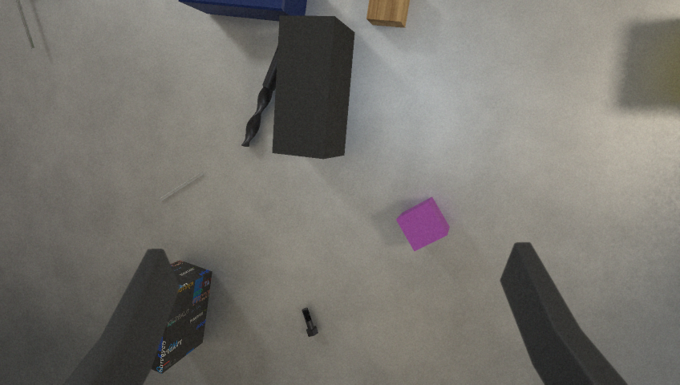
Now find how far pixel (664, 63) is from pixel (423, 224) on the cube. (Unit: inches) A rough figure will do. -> 7 inches
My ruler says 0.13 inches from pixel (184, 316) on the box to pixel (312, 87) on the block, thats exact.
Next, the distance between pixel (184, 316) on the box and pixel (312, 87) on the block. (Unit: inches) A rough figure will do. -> I think there's been a mix-up: it looks like 9 inches, not 0.13 inches.
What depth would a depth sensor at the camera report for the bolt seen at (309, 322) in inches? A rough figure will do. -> Estimated at 14 inches.
